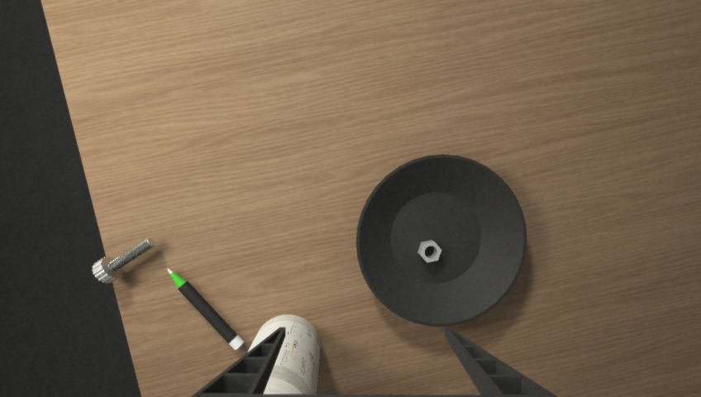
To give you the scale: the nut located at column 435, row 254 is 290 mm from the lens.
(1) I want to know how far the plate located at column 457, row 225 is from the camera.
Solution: 296 mm.
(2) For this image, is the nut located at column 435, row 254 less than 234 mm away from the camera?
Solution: No.
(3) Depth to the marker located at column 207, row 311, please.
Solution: 283 mm.
